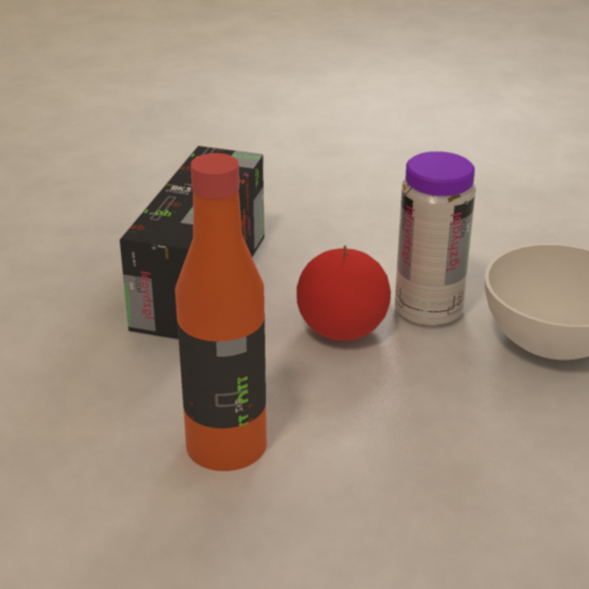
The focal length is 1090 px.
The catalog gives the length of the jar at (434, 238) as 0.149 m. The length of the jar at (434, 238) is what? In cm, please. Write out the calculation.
Physical size ≈ 14.9 cm, as given
There's nothing to calculate: the length is 14.9 cm.
